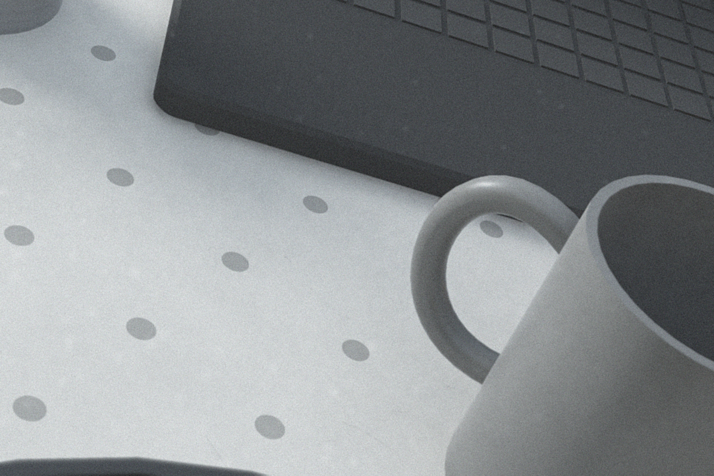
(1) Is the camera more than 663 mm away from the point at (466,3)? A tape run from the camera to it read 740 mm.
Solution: Yes
